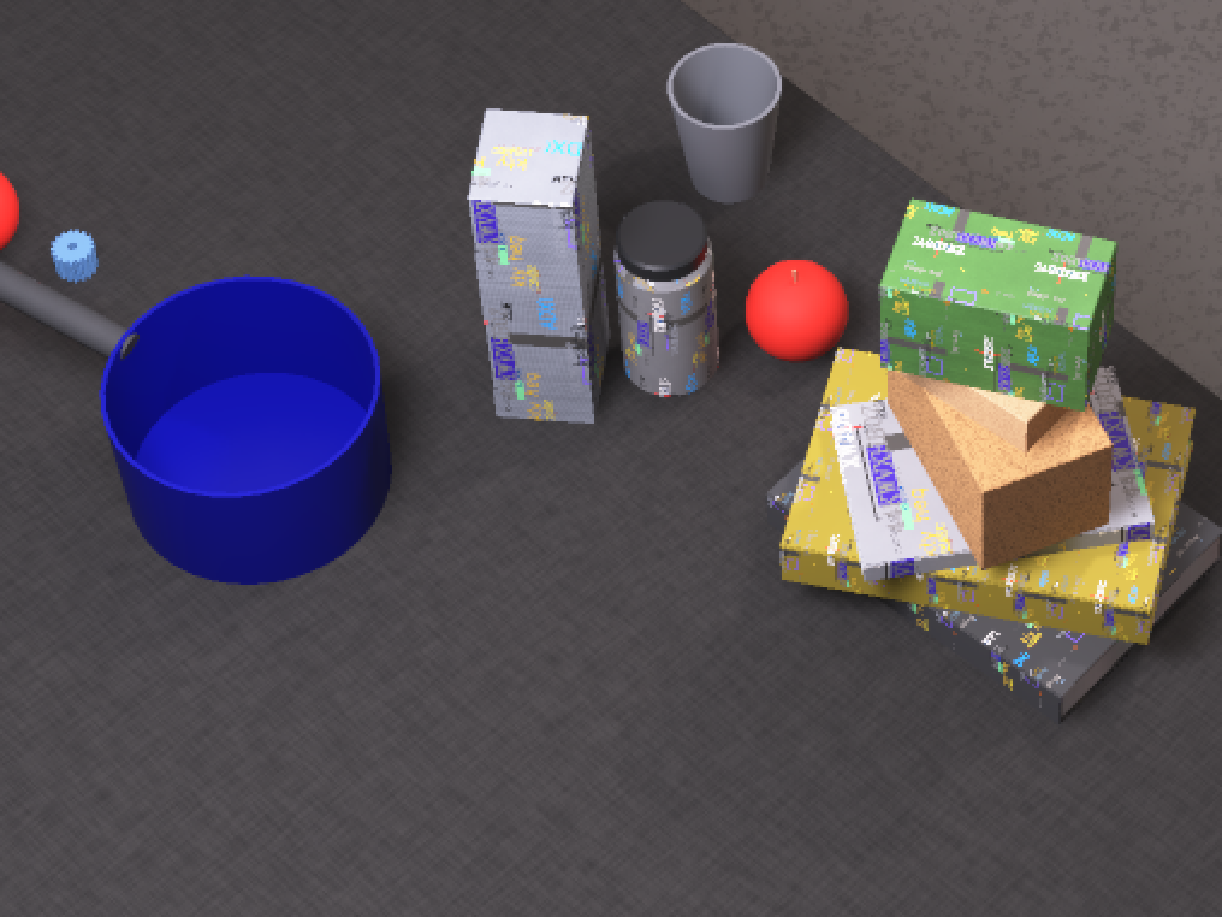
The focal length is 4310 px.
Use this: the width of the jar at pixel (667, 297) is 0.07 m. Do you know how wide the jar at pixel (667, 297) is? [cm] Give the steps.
Physical span: about 7.0 cm (given)
There's nothing to calculate: the width is 7.0 cm.
